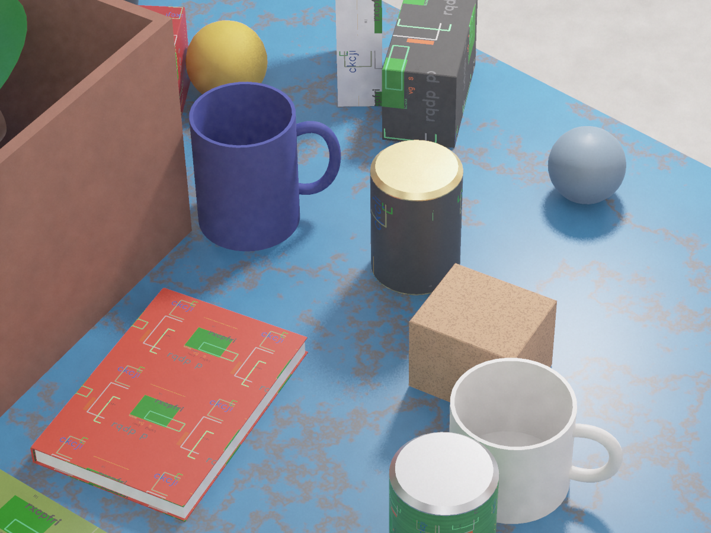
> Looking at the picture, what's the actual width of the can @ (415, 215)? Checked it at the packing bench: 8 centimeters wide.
8 centimeters
